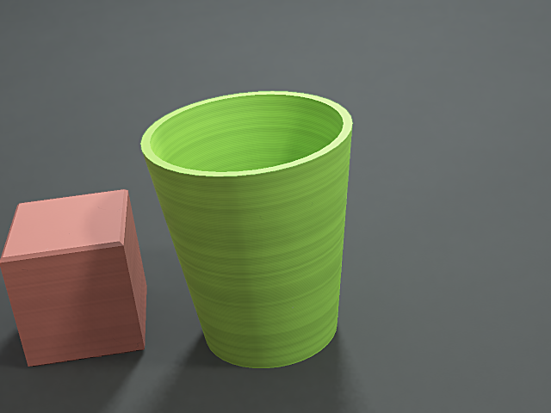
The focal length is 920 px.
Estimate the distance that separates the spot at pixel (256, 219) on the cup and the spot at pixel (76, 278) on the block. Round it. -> Around 3 inches.
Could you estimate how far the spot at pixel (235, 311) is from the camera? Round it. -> I'd say 12 inches.
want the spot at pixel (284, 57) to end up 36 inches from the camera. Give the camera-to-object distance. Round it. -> It's about 25 inches away.
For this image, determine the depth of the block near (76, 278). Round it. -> The camera is 13 inches from the block near (76, 278).
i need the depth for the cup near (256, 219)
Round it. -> Estimated at 11 inches.
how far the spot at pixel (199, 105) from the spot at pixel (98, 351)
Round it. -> They're about 4 inches apart.
